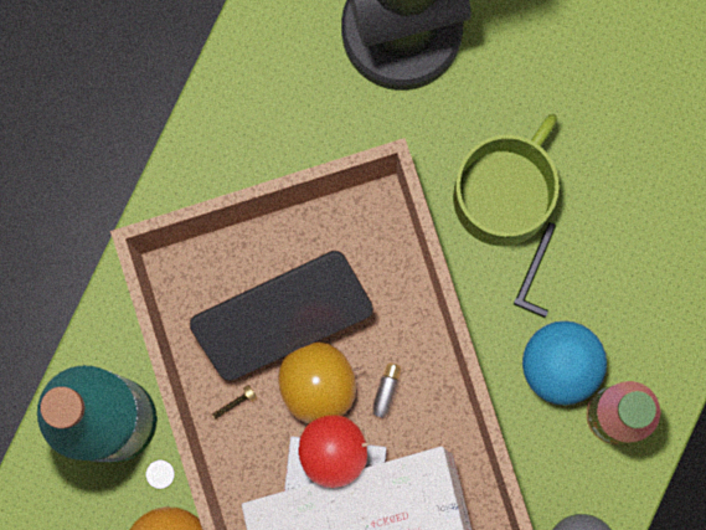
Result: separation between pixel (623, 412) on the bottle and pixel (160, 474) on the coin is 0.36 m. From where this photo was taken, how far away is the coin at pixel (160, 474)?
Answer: about 1.48 m
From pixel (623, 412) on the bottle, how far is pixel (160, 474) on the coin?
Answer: 0.36 m
